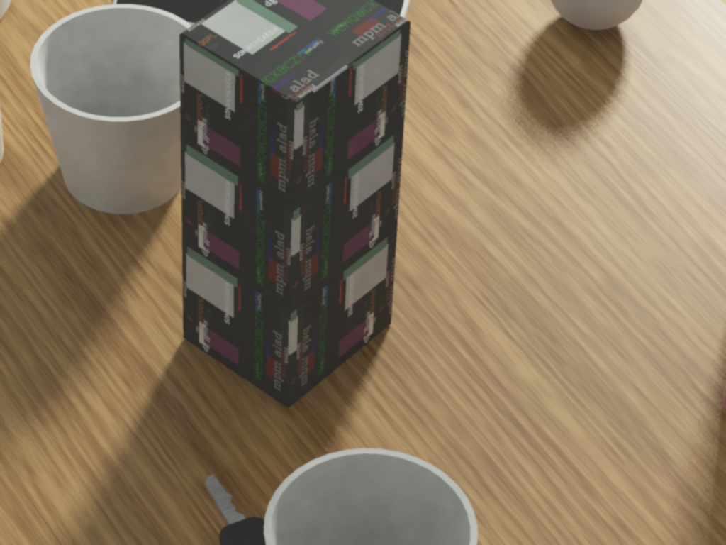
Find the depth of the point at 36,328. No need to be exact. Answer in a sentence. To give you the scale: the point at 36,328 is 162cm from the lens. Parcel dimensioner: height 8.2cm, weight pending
That's 162cm.
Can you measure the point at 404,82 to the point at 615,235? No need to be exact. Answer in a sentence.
It comes to 26cm.
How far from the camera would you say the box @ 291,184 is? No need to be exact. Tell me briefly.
Depth: 146cm.
